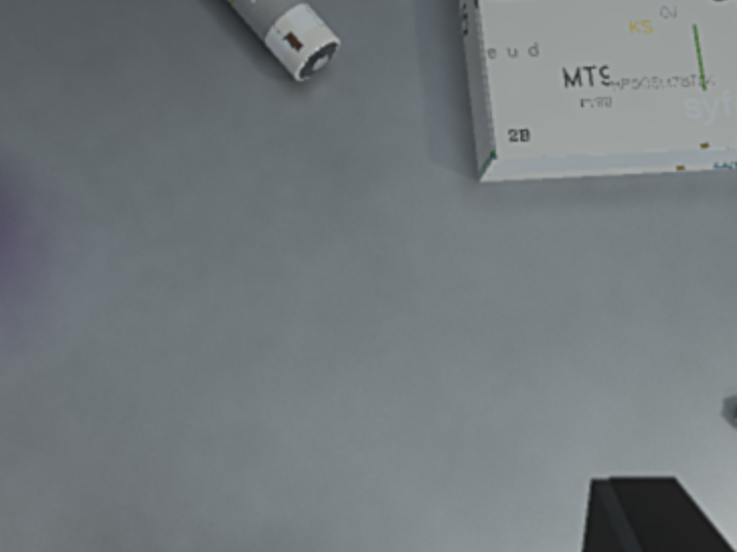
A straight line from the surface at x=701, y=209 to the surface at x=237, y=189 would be 15 cm long.
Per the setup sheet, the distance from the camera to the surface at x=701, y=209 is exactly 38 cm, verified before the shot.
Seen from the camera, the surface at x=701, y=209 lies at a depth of 38 cm.
